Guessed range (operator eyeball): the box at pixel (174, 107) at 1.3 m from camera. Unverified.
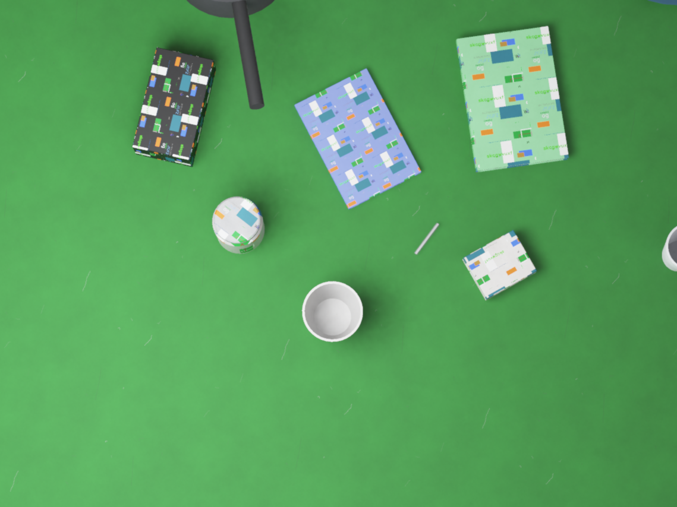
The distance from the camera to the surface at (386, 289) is 3.2 m.
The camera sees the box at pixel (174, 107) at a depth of 3.2 m.
